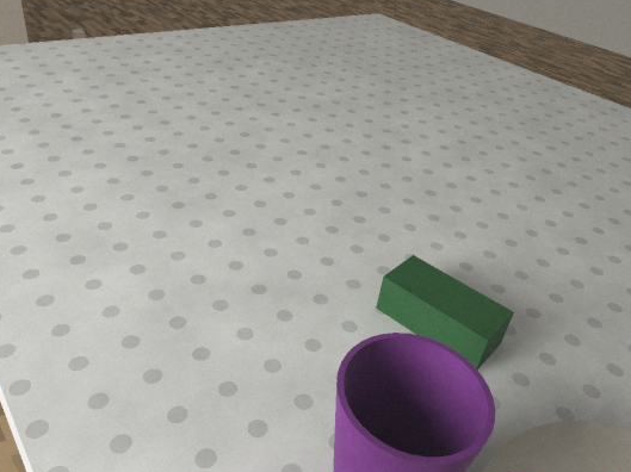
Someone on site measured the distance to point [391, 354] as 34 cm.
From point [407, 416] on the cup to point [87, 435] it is 23 cm.
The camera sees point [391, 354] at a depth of 34 cm.
